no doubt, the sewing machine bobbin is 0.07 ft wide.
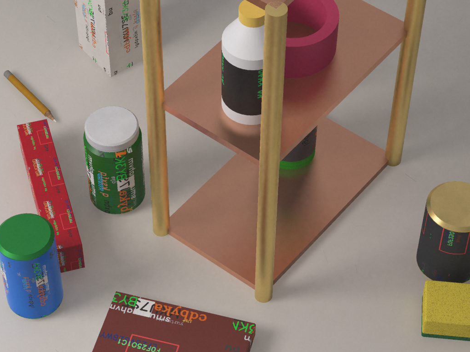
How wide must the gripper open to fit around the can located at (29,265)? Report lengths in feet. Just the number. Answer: 0.2
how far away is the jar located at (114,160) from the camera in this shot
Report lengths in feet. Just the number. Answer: 5.3
